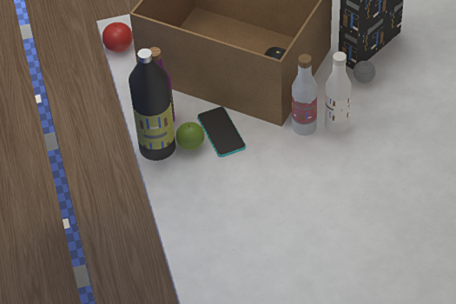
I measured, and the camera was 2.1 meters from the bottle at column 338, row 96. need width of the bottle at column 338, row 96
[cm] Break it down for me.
Depth = 210.0 cm (from the question)
Edge pixels: (326, 92), (350, 93)
Apparent size = sqrt((350 - 326)^2 + (93 - 92)^2) = 24 px
Focal length: about 1100 px
True size = depth * apparent size / focal length = 210.0 * 24 / 1100 = 4.6 cm
